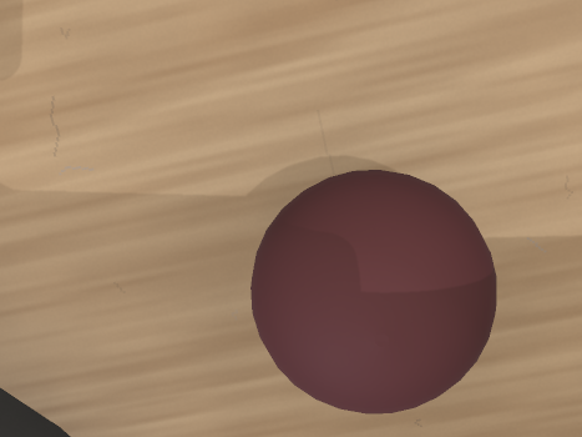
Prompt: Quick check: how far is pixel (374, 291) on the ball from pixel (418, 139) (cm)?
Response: 6

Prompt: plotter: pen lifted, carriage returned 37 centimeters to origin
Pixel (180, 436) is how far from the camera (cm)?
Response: 28

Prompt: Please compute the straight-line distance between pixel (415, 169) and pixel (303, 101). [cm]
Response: 3.3

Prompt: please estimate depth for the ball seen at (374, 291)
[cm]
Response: 20.8

